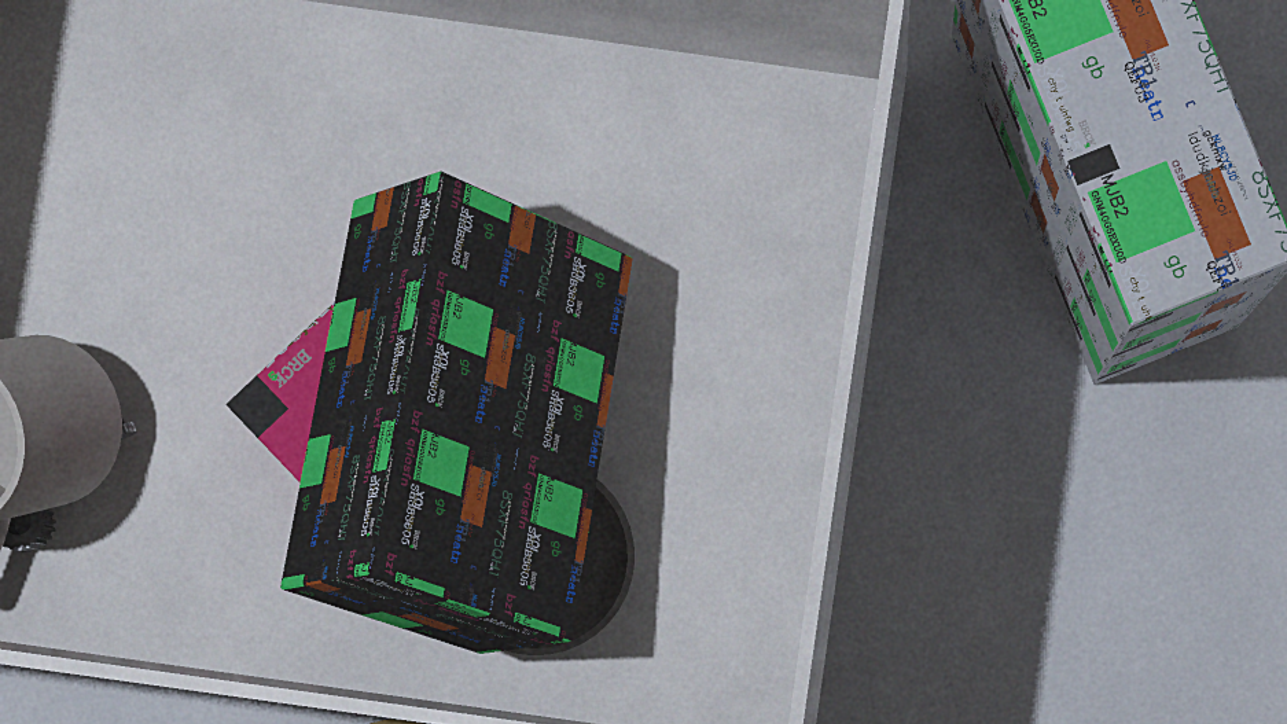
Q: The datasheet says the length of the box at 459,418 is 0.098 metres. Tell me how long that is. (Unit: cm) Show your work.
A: Actual span = 9.8 cm, as given
No estimate is needed, so the answer is 9.8 cm.
